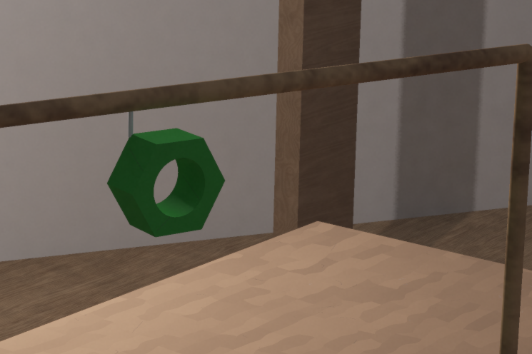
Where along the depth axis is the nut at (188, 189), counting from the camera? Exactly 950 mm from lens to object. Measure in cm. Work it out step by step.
Distance from the camera ≈ 95.0 cm (as stated)
Answer: 95.0 cm
